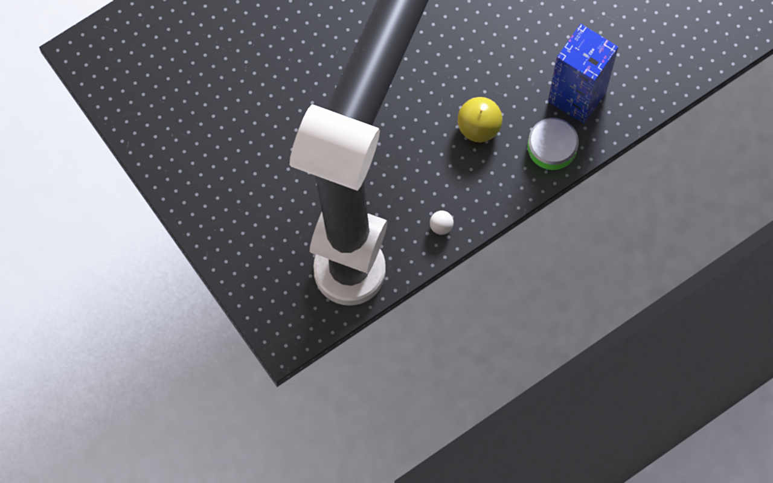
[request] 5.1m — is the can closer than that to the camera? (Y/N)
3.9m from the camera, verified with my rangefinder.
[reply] Y.
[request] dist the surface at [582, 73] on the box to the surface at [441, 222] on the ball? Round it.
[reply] ~0.3m.
